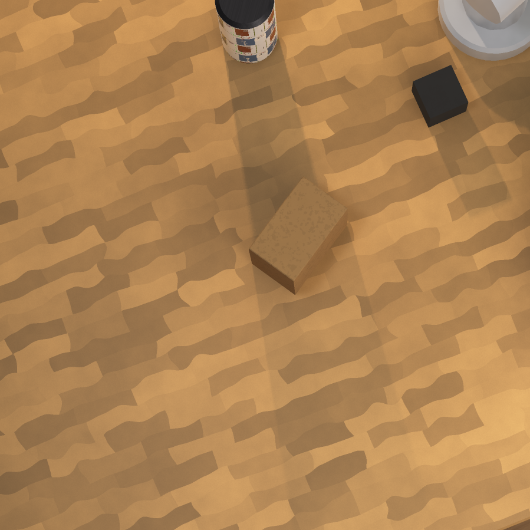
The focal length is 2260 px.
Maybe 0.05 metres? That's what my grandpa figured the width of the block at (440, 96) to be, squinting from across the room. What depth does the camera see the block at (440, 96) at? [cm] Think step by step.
Real size ≈ 4.3 cm
Endpoints: (419, 105), (460, 86)
Size in pixels = √((460 - 419)² + (105 - 86)²) = 45 px
Depth = focal length · real size / size in pixels = 2260 · 4.3 / 45 = 216.0 cm
